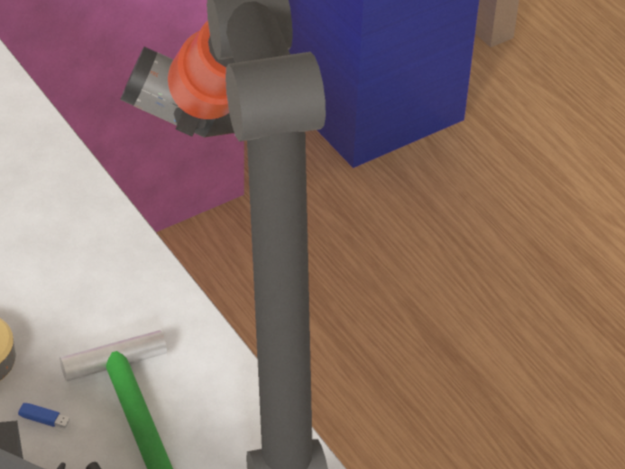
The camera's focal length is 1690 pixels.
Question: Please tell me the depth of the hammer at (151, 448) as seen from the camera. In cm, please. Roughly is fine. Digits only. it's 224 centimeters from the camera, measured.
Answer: 224

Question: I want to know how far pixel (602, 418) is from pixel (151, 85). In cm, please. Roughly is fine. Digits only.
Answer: 196

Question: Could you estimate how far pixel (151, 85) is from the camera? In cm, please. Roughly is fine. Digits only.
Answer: 229

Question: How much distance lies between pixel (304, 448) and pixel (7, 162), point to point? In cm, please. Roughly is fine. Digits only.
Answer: 90

